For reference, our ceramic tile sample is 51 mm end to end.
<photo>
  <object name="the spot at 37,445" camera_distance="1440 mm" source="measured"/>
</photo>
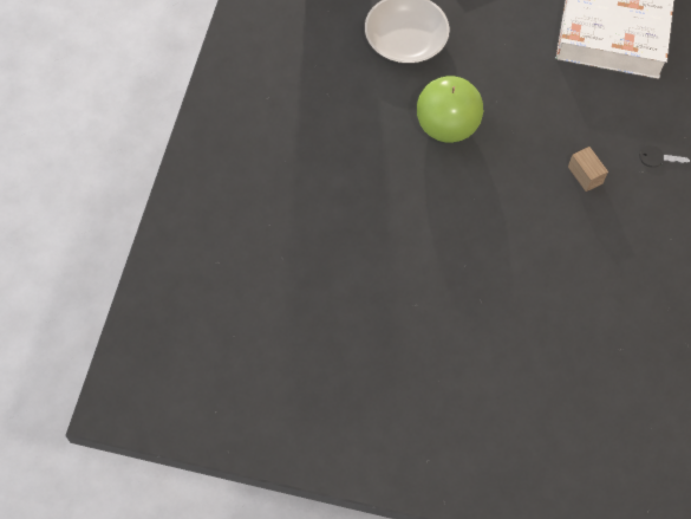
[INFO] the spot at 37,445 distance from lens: 1440 mm
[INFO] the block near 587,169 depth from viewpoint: 959 mm
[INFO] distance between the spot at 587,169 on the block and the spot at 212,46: 356 mm
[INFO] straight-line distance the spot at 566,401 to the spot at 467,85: 275 mm
